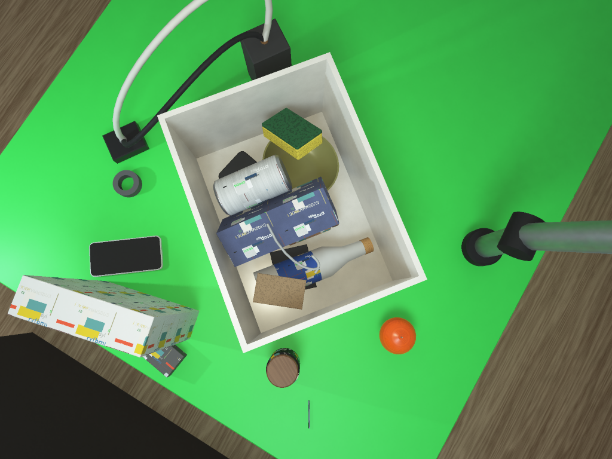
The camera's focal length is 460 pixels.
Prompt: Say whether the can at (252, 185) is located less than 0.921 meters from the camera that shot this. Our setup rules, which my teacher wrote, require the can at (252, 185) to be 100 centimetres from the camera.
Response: Yes.

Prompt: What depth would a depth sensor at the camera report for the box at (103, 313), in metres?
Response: 0.638

